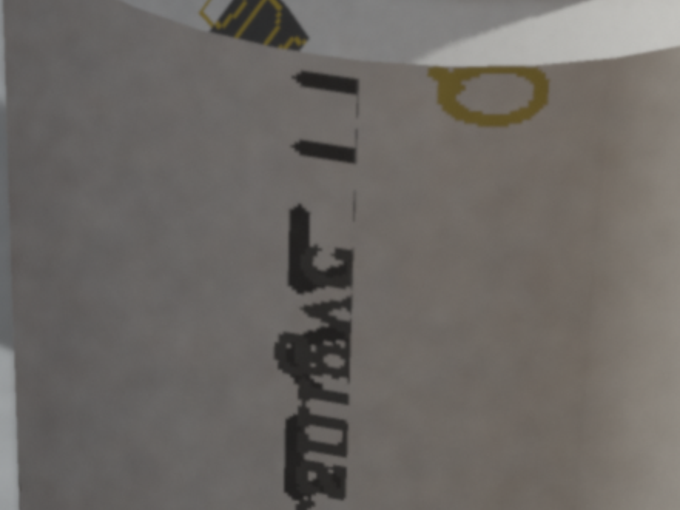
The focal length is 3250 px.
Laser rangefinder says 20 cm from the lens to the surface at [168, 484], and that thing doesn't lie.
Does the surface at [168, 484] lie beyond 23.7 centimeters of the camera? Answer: no
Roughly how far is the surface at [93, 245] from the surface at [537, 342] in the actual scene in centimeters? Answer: 2.8 centimeters
